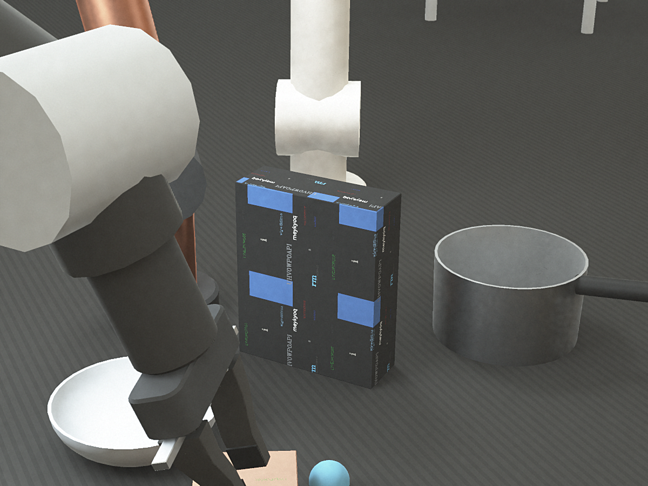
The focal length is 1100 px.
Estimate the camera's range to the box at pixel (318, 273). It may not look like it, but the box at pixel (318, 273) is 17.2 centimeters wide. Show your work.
Real size ≈ 17.2 cm (given)
Edges: (237, 274), (397, 280)
Size in the image = √((397 − 237)² + (280 − 274)²) = 160 px
Depth = focal length × real size ÷ size in the image = 1100 × 17.2 ÷ 160 = 118.2 cm
